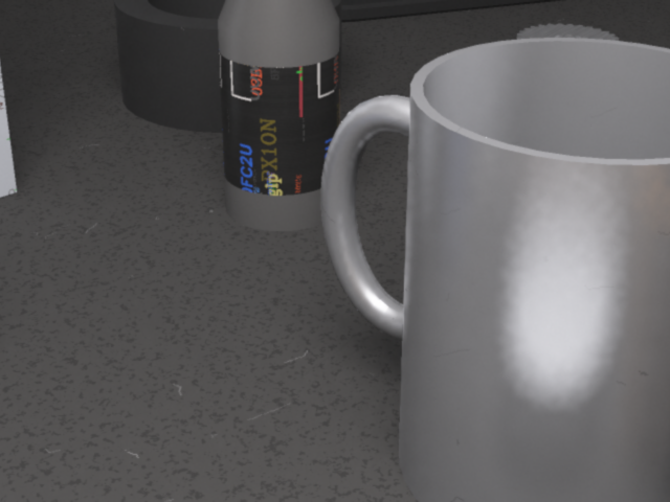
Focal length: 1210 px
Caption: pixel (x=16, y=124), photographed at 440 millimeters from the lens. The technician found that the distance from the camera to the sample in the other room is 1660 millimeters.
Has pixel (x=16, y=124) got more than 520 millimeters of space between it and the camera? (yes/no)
No.

